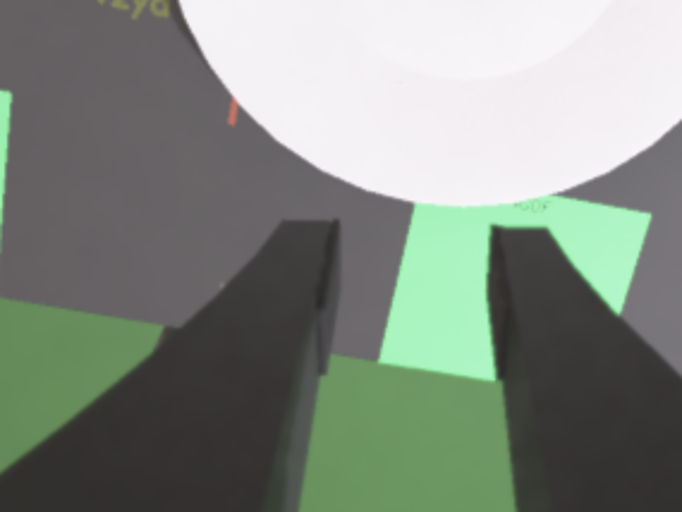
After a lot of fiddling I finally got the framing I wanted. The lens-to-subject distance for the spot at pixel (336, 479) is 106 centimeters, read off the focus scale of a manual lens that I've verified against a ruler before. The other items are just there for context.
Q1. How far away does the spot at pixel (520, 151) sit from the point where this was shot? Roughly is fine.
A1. Depth: 28 centimeters.

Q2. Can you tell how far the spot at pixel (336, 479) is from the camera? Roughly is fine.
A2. 106 centimeters from the camera.

